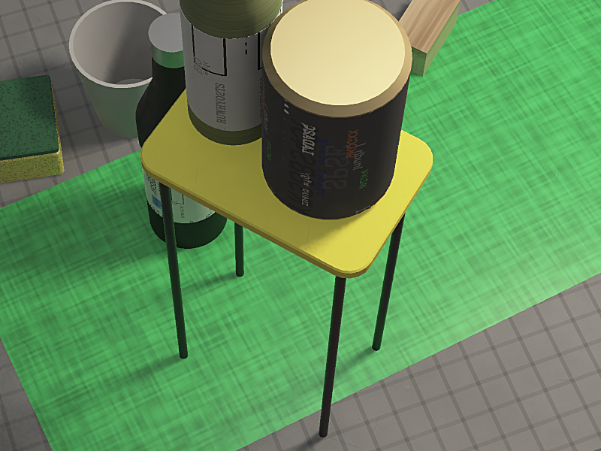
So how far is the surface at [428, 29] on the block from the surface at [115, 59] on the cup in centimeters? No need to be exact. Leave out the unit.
25
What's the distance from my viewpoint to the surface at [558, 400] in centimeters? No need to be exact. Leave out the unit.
102
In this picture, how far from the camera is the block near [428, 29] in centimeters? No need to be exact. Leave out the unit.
113
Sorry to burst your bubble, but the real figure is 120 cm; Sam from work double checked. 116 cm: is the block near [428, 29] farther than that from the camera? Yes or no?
Yes.
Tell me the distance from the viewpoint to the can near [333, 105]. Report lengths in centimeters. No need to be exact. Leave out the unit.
72
